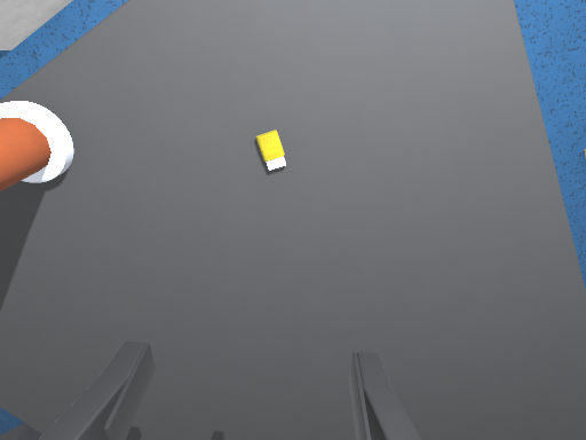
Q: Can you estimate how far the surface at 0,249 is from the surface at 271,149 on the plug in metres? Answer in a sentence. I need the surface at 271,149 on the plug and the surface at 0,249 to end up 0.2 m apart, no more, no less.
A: I get 0.389 m.
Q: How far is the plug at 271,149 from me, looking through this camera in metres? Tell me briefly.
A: Estimated at 0.402 m.
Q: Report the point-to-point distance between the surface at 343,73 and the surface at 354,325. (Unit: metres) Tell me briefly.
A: About 0.369 m.
